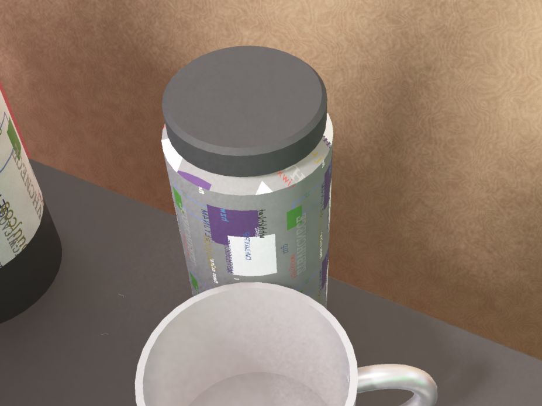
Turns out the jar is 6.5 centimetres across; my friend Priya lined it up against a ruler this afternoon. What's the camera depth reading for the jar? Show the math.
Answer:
Physical size ≈ 6.5 cm, as given
Opposite edges: (168, 172), (331, 178)
Apparent size = √((331 - 168)² + (178 - 172)²) = 163 px
Focal length ≈ 750 px
Distance = focal length × physical size / apparent size = 750 × 6.5 / 163 = 29.9 cm
